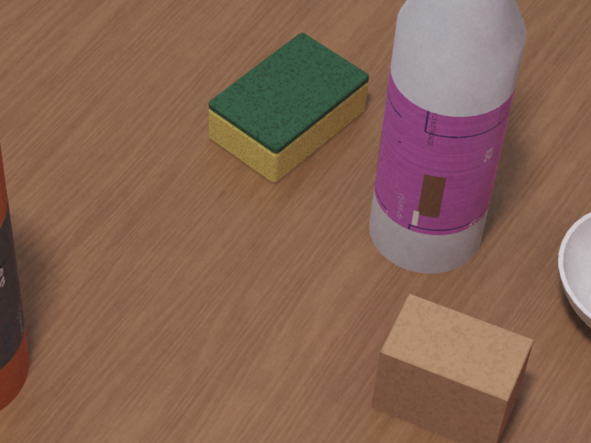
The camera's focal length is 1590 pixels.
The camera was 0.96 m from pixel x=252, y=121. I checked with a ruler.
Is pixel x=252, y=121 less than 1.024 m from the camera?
yes
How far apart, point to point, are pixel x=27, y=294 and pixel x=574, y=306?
about 0.308 m
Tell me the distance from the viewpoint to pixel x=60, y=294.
about 0.909 m
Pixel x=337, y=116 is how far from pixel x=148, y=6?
about 0.17 m
